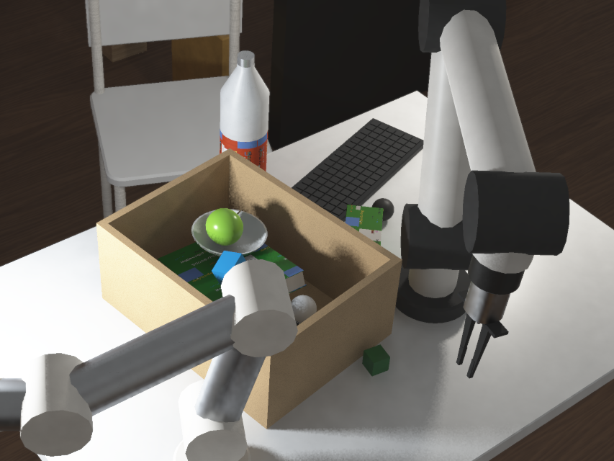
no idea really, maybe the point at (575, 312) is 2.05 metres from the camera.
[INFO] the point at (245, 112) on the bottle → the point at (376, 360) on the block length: 0.51 metres
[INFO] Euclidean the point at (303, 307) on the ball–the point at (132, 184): 1.24 metres
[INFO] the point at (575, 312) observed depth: 2.08 metres
